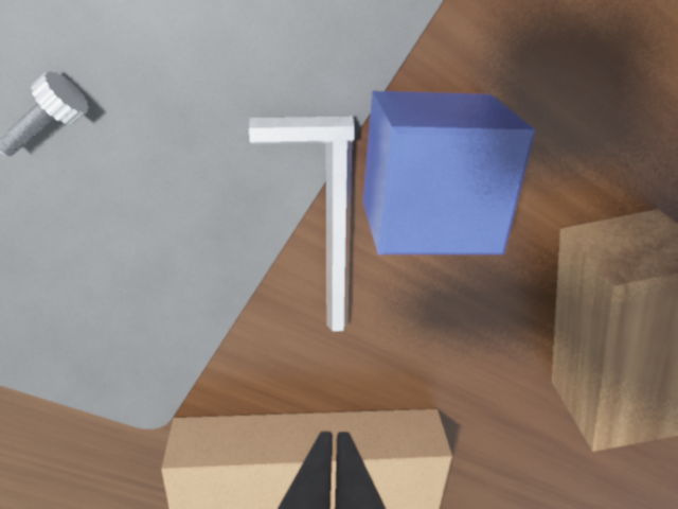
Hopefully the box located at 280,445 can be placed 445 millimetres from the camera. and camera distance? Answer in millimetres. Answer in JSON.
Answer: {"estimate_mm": 226}
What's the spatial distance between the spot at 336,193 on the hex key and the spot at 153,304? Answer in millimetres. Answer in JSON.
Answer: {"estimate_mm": 86}
